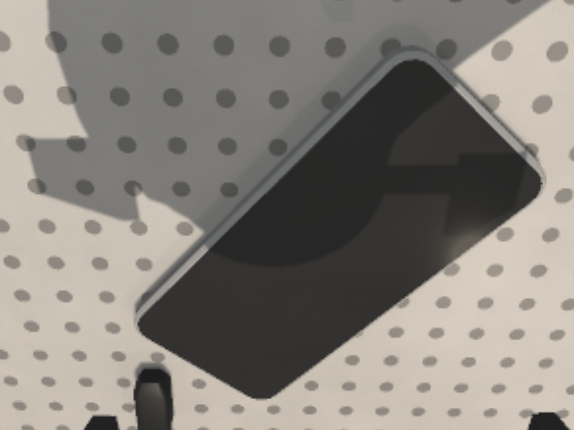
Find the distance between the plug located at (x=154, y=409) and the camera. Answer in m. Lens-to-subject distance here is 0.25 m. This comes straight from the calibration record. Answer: 0.25
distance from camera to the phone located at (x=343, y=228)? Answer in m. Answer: 0.207
